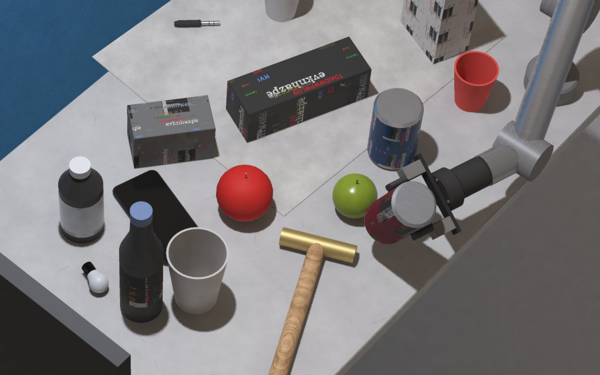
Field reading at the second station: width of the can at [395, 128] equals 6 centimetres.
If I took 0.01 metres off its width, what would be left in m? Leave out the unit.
0.05
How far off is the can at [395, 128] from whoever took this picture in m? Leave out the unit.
2.39
